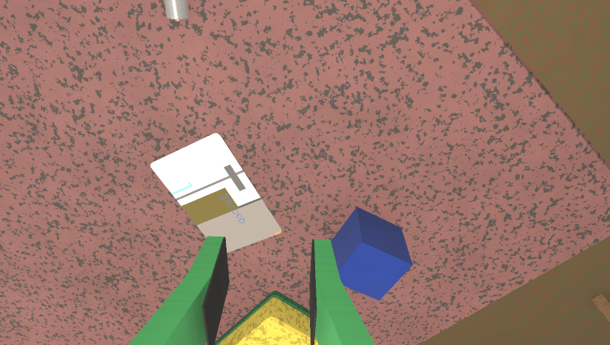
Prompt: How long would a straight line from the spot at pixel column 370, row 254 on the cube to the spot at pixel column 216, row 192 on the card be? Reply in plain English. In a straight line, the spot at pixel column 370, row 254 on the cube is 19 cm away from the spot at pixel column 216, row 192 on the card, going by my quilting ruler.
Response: Taking depth into account, the spot at pixel column 370, row 254 on the cube and the spot at pixel column 216, row 192 on the card are 19 cm apart.

